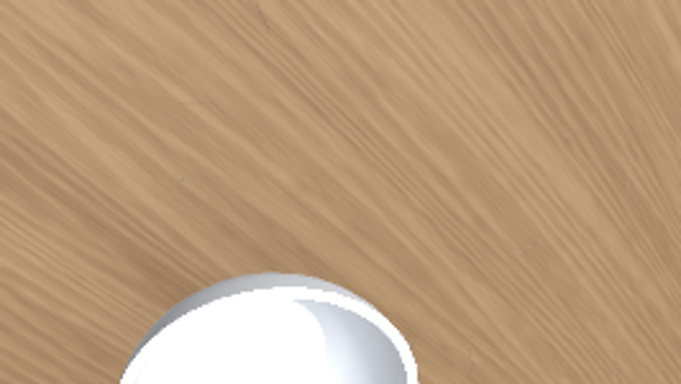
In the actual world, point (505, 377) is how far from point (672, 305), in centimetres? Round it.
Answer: Approx. 8 centimetres
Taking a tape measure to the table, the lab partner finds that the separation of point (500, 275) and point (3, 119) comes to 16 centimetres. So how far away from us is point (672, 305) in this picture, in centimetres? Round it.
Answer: Approx. 27 centimetres
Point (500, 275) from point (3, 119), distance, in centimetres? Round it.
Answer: 16 centimetres
